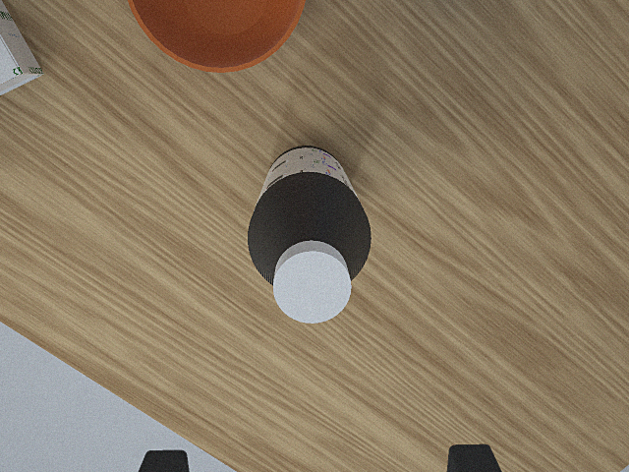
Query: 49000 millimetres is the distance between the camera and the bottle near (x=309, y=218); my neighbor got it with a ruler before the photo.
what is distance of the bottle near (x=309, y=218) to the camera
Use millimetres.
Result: About 210 millimetres, going by the photo. Is 49000 millimetres a typo?
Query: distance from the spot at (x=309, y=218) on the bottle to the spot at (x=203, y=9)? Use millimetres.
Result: 205 millimetres
